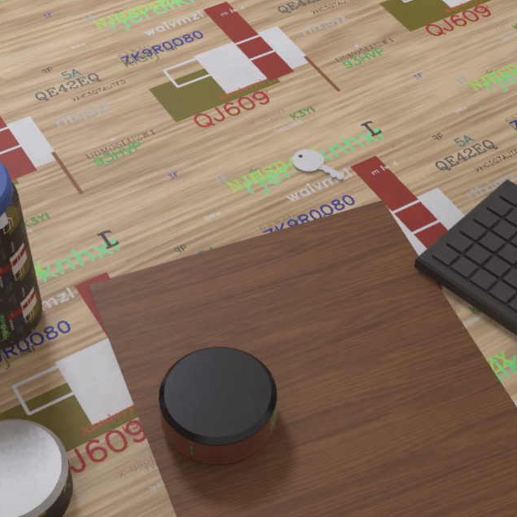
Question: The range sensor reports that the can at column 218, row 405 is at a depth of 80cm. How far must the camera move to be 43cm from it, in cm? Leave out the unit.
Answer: 37

